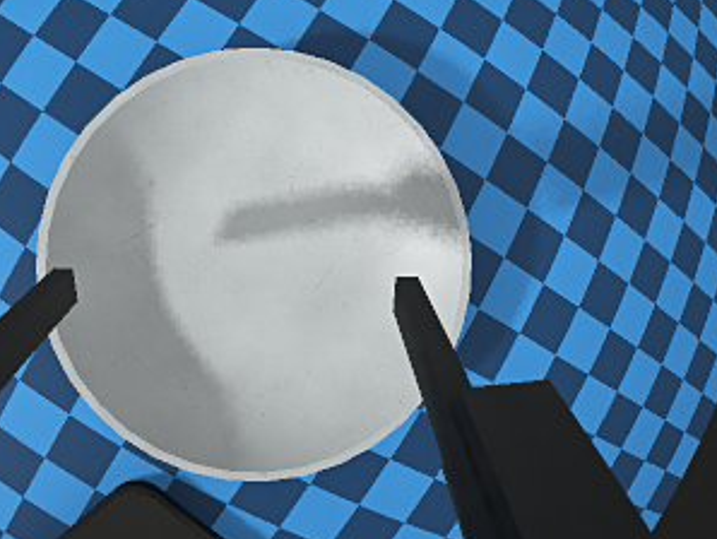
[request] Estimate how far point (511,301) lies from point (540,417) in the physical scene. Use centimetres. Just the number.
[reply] 11.8
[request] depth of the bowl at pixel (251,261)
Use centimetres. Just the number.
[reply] 15.7
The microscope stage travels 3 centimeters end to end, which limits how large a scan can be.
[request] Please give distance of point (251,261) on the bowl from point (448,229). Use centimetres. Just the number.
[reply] 6.1
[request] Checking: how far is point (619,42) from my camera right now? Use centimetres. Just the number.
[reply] 19.6
